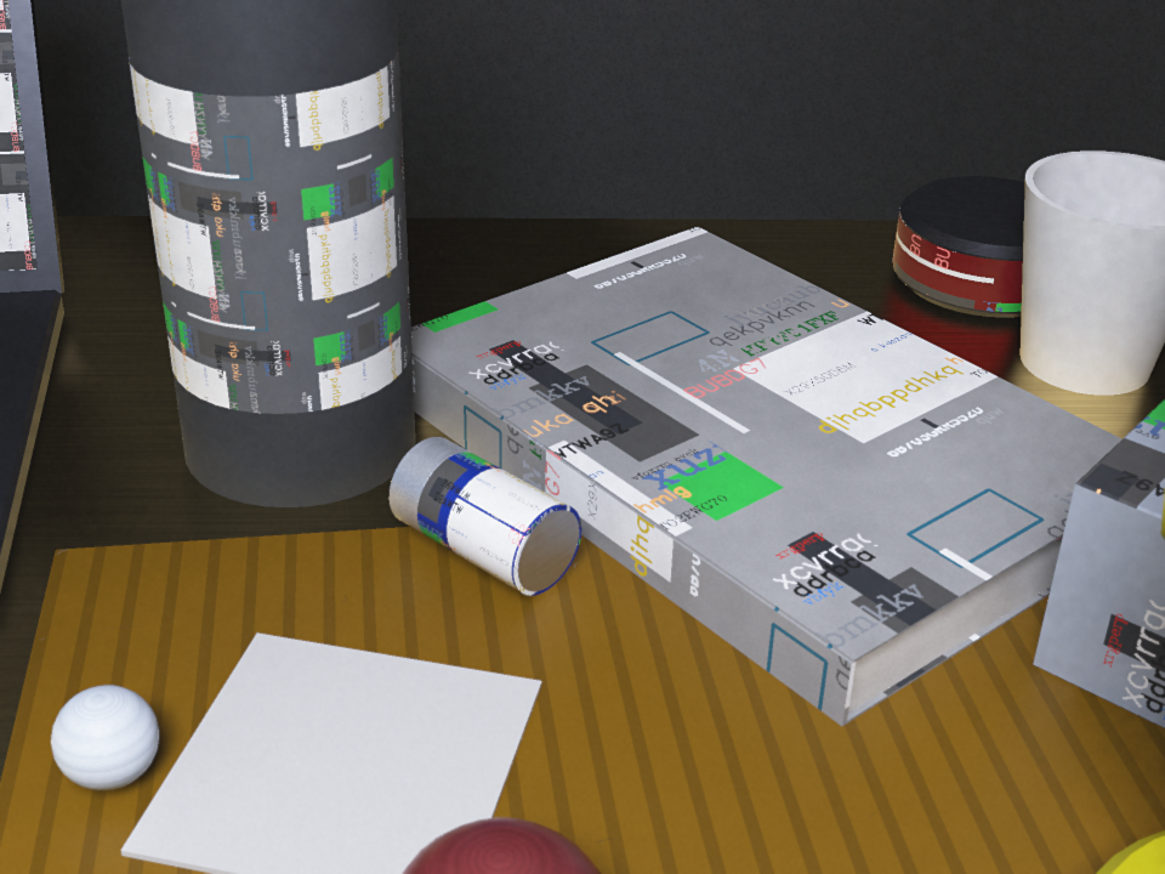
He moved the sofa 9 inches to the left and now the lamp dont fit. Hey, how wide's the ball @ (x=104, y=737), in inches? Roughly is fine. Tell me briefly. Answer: Around 1 inch across.
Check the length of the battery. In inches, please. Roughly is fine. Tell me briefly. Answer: About 3 inches.
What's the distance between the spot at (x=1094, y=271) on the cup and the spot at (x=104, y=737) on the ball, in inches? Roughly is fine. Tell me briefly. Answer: Around 16 inches, point to point.
